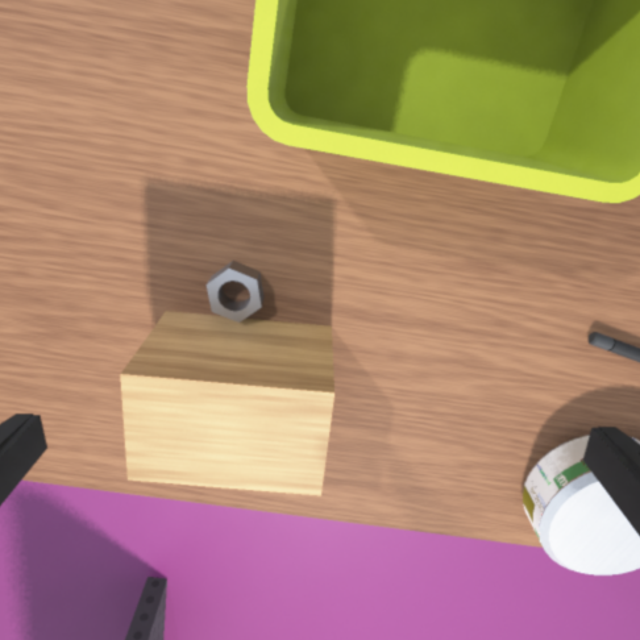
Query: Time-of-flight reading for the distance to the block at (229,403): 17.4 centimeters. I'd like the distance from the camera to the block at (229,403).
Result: 17.4 centimeters.
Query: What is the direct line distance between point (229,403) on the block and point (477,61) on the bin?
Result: Roughly 14.9 centimeters.
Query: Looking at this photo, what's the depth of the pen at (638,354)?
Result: Roughly 22.1 centimeters.
